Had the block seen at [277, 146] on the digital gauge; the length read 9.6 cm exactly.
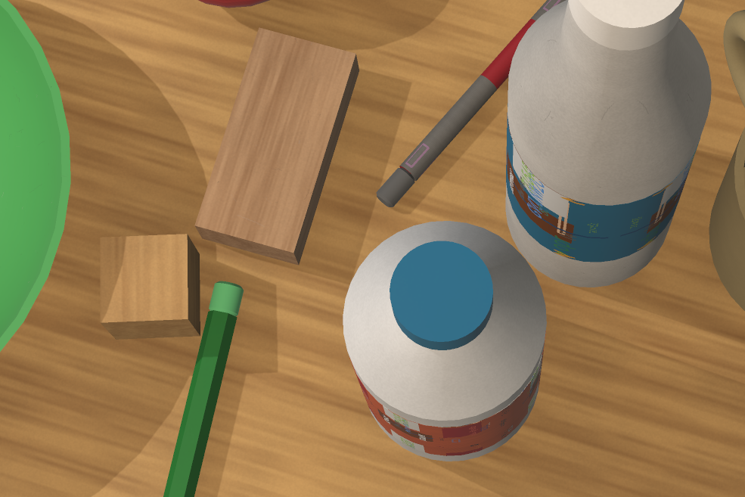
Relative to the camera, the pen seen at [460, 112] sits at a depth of 90 cm.
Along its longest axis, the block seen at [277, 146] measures 9.6 cm.
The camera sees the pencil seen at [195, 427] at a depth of 86.7 cm.
